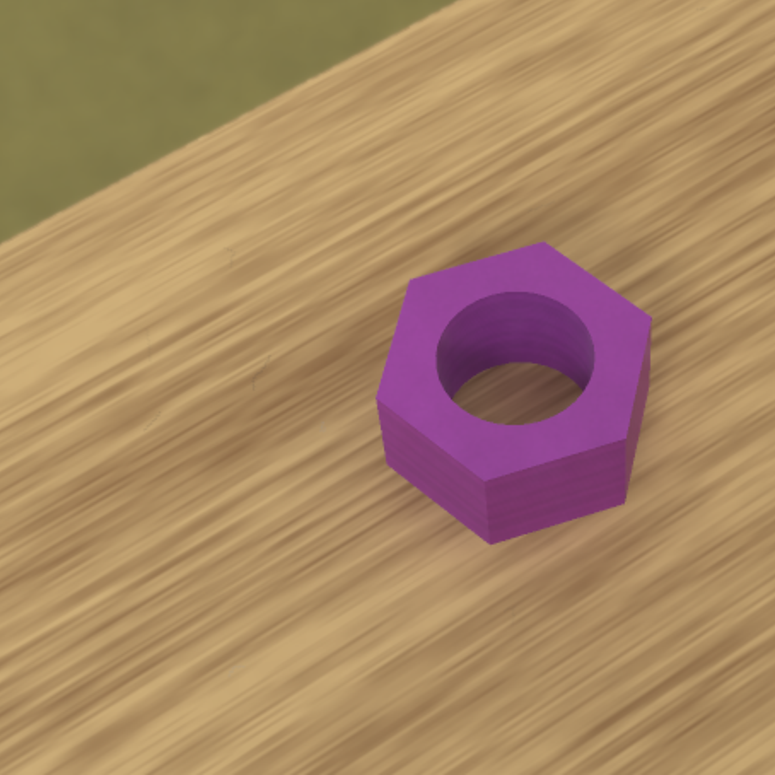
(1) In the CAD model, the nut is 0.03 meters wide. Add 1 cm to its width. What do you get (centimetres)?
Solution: 4 cm
